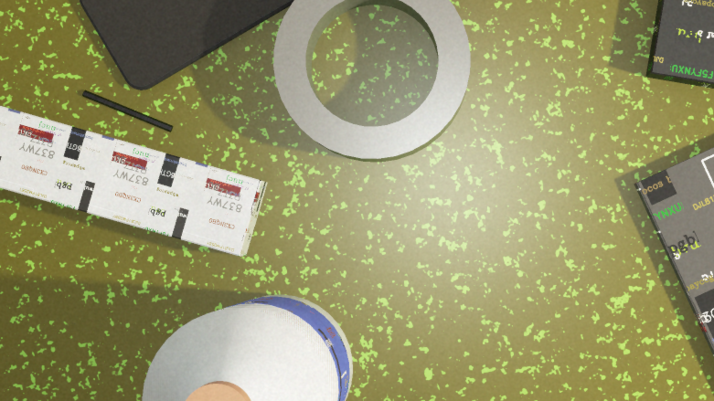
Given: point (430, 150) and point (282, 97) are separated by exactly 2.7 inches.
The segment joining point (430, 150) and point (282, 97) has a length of 2.7 inches.
